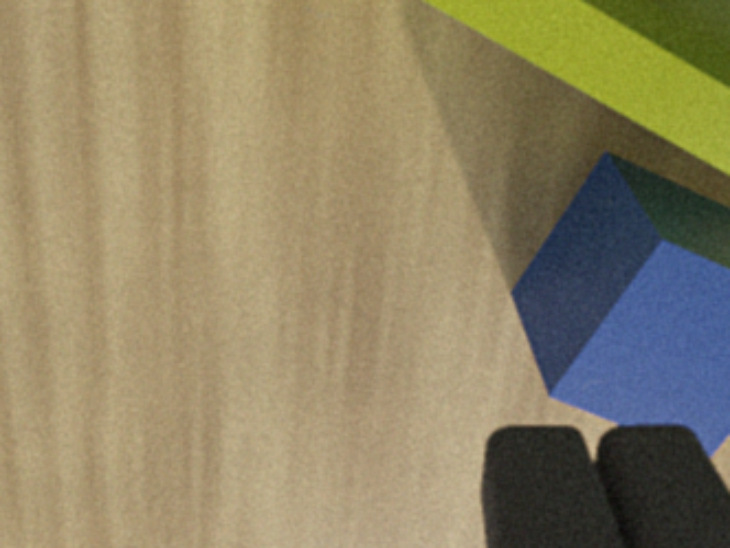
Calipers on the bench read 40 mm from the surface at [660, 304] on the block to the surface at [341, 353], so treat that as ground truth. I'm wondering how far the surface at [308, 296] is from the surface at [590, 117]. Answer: Roughly 37 mm.
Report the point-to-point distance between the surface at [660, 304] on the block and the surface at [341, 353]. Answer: 40 mm.
